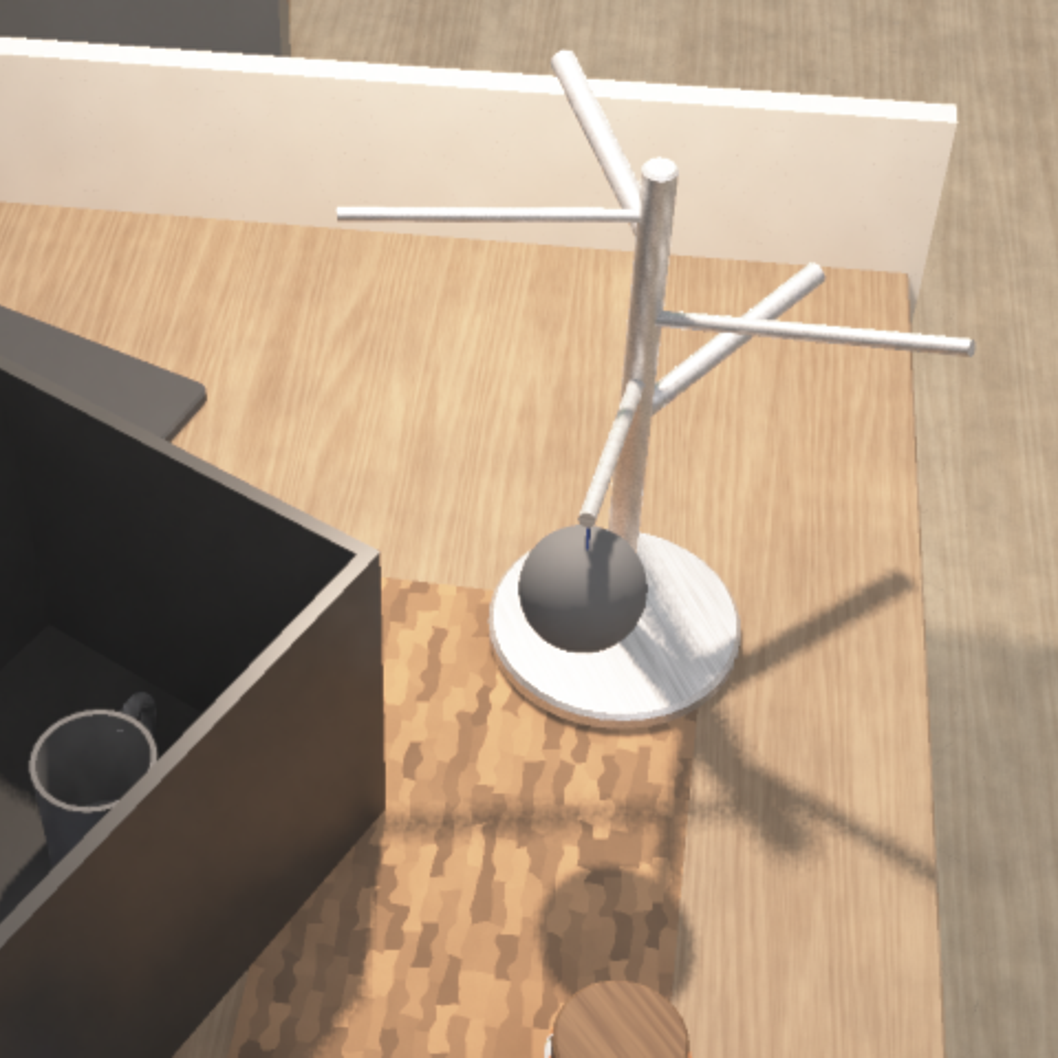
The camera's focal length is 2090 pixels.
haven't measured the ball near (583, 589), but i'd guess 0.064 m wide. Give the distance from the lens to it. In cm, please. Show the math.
Physical size ≈ 6.3 cm
Opposite edges: (537, 544), (626, 633)
Apparent size = √((626 − 537)² + (633 − 544)²) = 126 px
Depth = focal length × physical size / apparent size = 2090 × 6.3 / 126 = 104.5 cm
